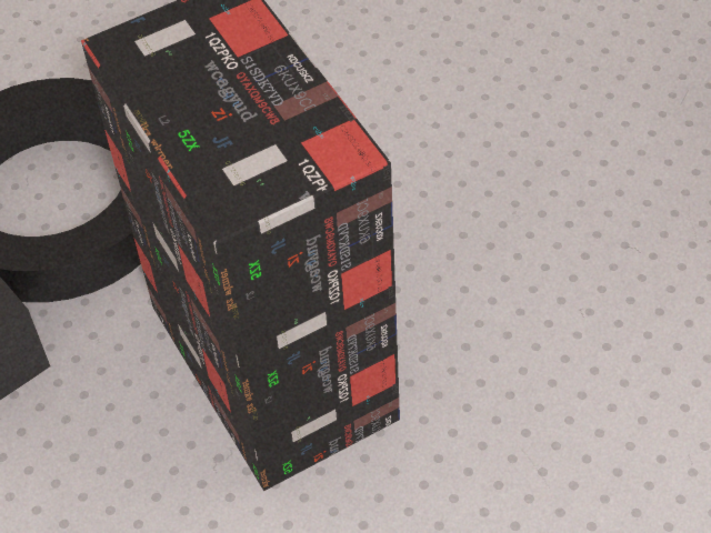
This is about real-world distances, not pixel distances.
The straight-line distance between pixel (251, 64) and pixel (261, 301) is 8.1 centimetres.
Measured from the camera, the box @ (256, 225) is 46.9 centimetres away.
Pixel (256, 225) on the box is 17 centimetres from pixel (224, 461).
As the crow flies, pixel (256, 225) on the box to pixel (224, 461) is 17 centimetres.
